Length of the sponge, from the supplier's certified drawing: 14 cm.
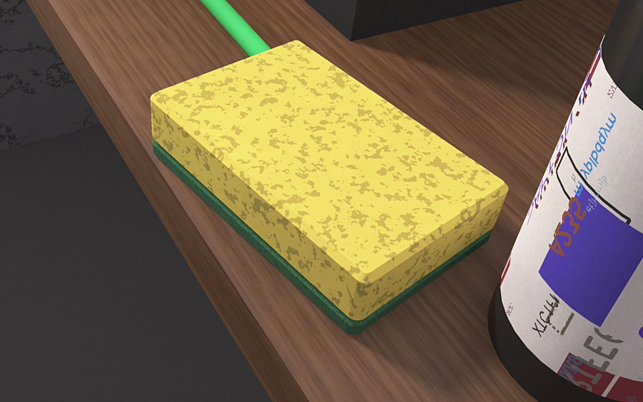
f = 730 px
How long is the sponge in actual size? 14 cm.
